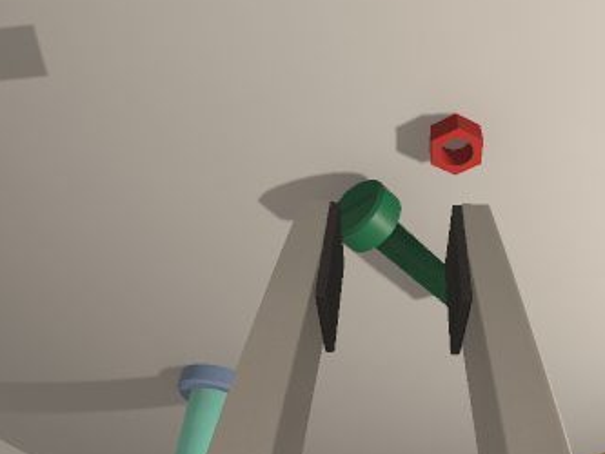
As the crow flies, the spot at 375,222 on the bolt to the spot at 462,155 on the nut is 6 centimeters.
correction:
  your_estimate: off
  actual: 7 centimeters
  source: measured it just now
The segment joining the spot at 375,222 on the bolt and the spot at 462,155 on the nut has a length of 7 centimeters.
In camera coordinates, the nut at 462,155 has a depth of 29 centimeters.
